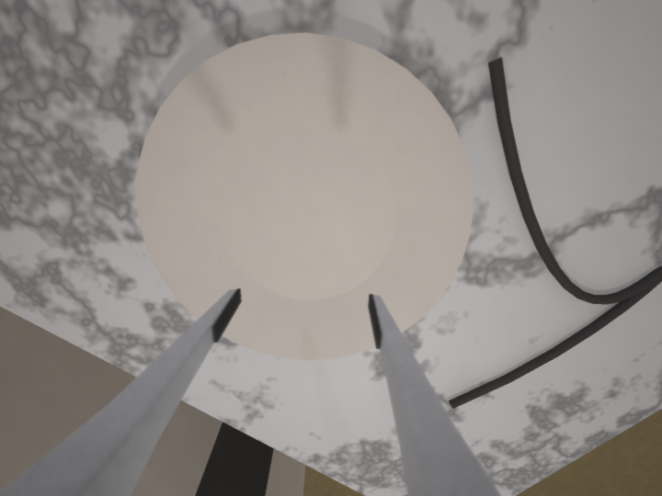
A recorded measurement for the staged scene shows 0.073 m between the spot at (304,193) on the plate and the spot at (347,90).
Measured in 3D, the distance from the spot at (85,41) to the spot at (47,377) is 0.627 m.
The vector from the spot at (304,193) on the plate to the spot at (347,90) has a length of 0.073 m.
